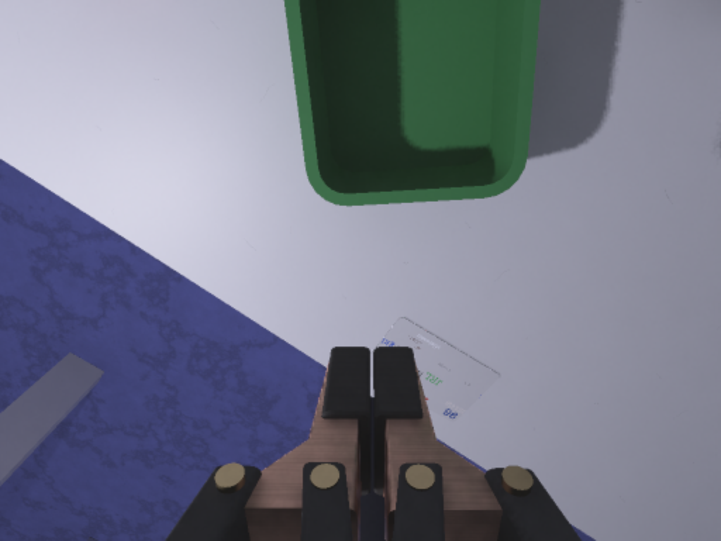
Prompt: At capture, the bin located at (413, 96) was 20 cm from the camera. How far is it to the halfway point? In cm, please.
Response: 10

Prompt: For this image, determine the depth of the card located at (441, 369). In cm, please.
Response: 26.5

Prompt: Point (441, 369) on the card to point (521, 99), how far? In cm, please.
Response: 16.4

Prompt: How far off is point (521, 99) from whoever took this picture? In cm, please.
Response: 15.8

